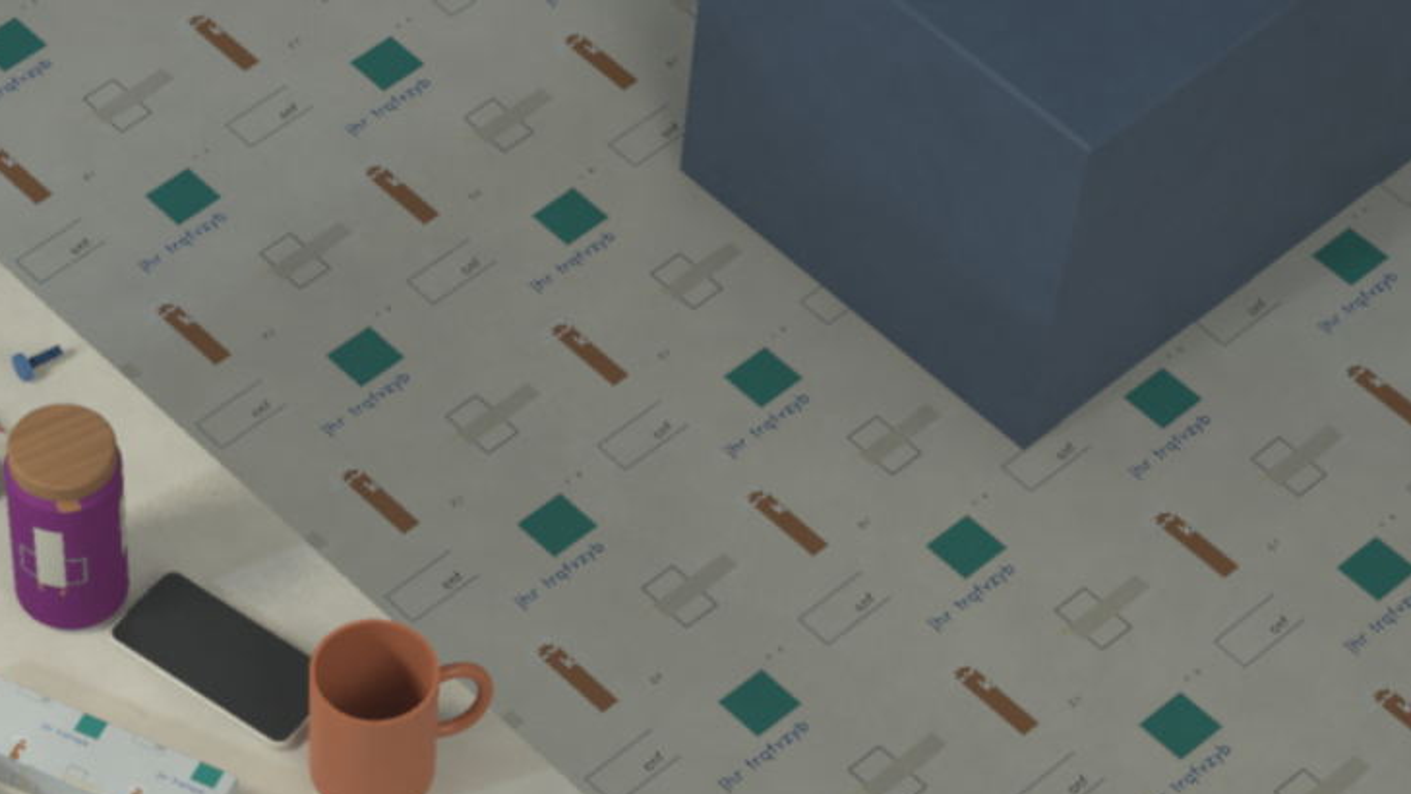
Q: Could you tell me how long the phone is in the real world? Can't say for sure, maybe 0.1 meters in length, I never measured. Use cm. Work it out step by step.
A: Distance ~ 270.9 cm
Edge pixels: (135, 602), (308, 713)
Size in pixels = sqrt((308 - 135)**2 + (713 - 602)**2) = 206 px
Focal length ~ 4330 px
Physical size = distance * size in pixels / focal length = 270.9 * 206 / 4330 = 12.9 cm
